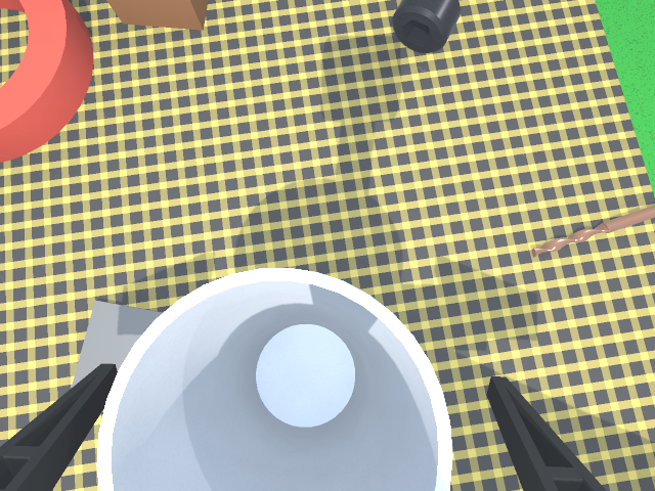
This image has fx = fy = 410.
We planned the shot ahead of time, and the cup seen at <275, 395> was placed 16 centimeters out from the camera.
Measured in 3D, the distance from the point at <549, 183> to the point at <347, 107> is 9.4 centimeters.
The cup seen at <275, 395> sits 16 centimeters from the camera.
